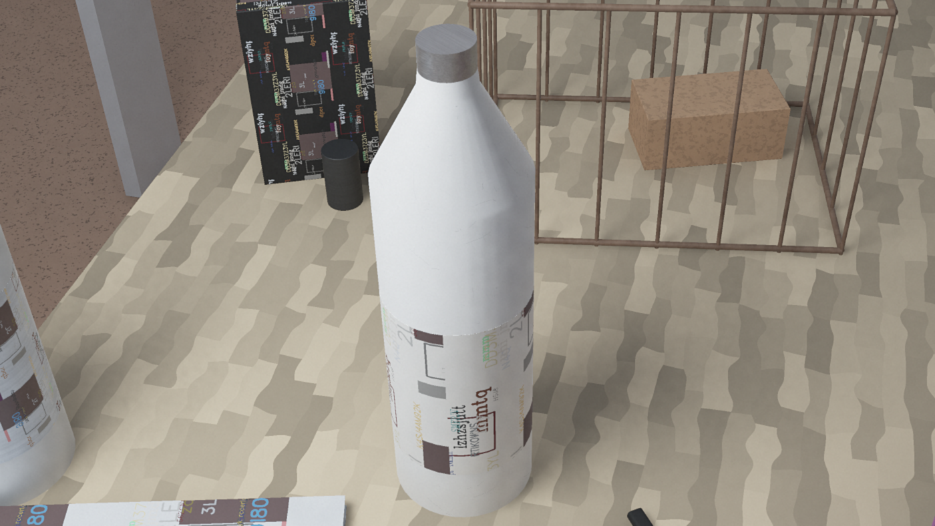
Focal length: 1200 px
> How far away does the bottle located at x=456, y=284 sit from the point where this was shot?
62 cm
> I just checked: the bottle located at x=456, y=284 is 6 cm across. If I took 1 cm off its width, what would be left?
5 cm
